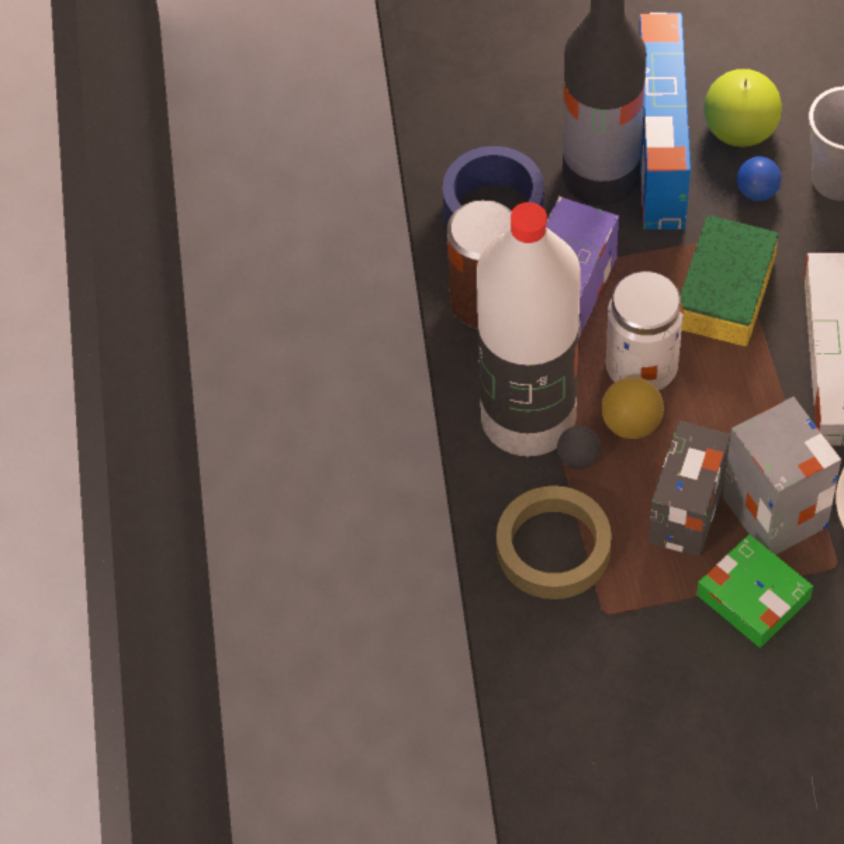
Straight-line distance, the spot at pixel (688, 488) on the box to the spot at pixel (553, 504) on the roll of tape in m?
~0.13 m
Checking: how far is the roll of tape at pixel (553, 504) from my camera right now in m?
~2.33 m
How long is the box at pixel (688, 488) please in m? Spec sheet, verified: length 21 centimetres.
0.21 m
